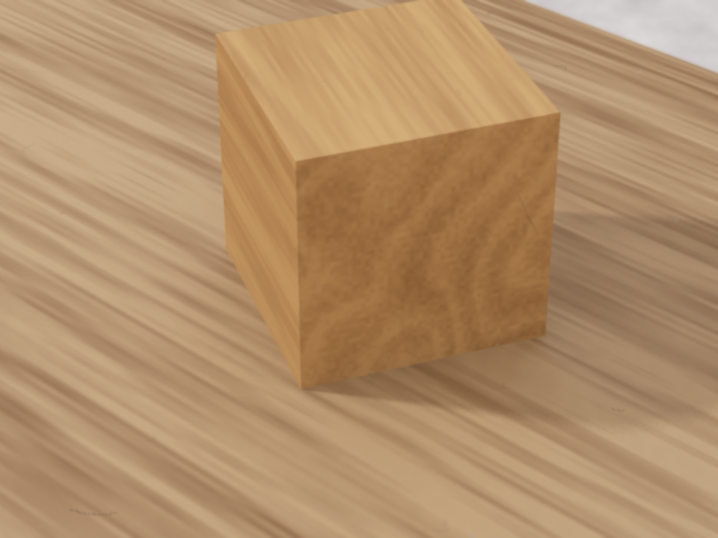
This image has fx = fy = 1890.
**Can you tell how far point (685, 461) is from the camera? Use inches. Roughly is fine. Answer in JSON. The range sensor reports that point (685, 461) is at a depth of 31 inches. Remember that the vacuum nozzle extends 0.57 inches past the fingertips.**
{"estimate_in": 31}

